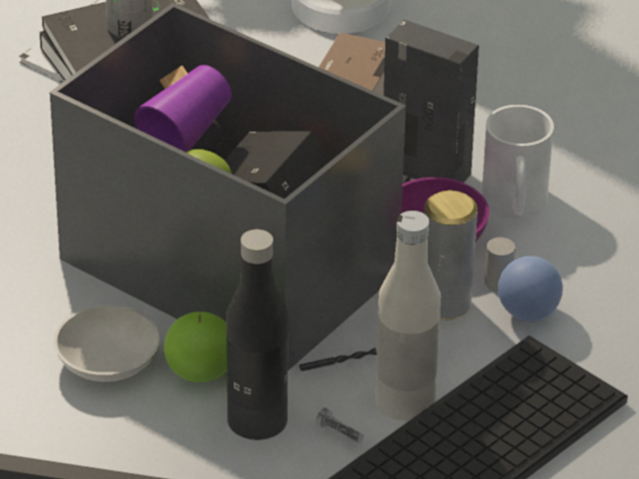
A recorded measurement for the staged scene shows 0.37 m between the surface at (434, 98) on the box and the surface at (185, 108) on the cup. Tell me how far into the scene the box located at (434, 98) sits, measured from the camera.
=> 3.64 m
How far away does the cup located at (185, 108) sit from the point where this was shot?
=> 3.43 m
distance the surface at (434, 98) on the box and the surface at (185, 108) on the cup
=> 0.37 m
